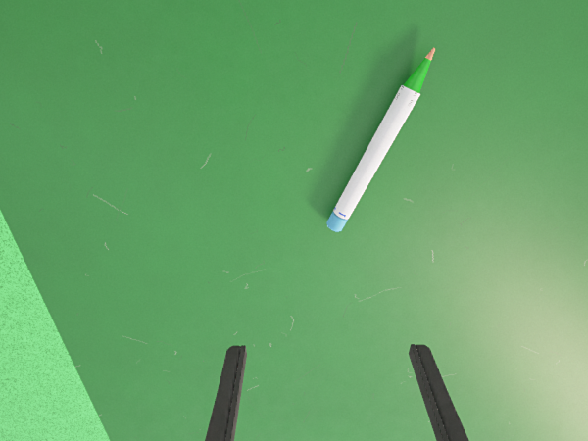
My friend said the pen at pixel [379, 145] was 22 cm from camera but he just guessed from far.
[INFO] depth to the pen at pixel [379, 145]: 17 cm
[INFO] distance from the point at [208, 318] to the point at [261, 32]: 20 cm
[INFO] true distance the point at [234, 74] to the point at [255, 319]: 18 cm
